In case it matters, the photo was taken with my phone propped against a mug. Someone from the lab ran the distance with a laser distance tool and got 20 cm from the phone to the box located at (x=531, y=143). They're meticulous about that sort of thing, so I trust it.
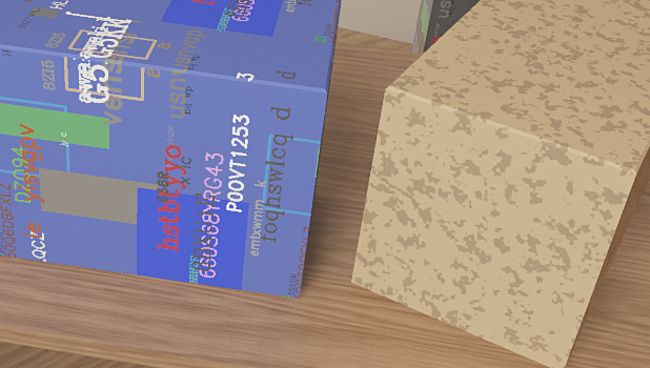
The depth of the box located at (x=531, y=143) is 20 cm.
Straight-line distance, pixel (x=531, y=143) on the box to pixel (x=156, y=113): 8.1 cm.
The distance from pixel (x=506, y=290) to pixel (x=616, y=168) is 4.2 cm.
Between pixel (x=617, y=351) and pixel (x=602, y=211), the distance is 5.1 cm.
